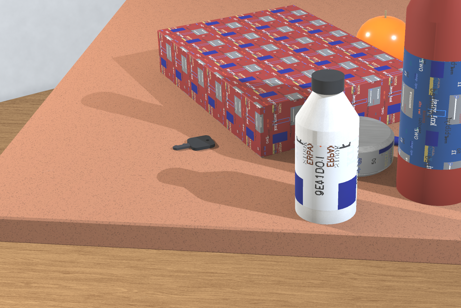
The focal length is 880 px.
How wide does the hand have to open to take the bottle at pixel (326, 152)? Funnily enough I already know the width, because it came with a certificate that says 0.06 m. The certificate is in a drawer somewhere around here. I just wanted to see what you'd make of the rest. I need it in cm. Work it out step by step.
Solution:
True size = 6.0 cm (your figure)
Answer: 6.0 cm
